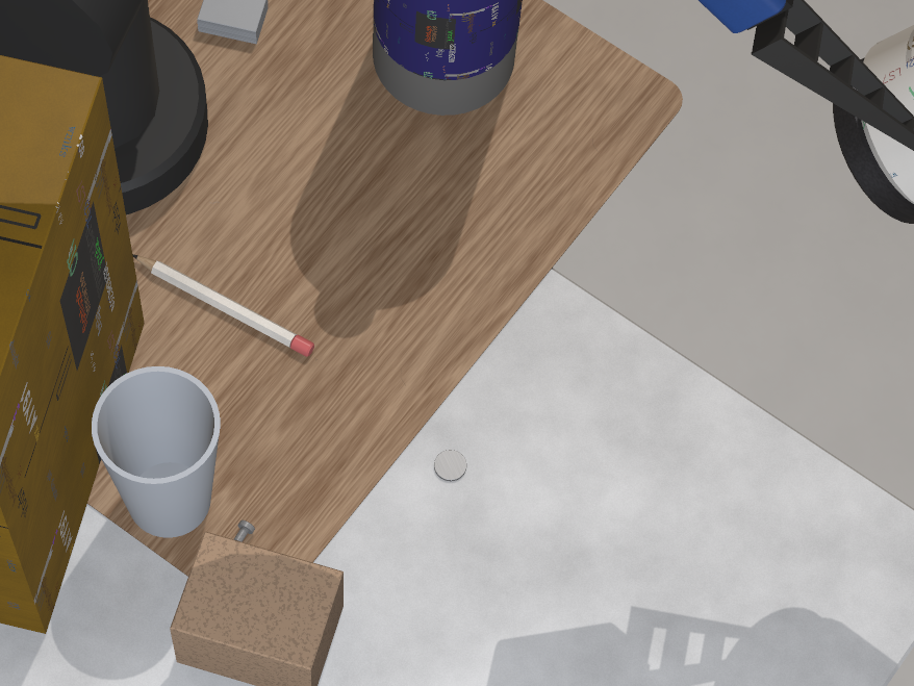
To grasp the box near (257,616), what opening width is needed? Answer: Roughly 0.08 metres.
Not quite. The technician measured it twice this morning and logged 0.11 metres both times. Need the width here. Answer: 0.11 metres.
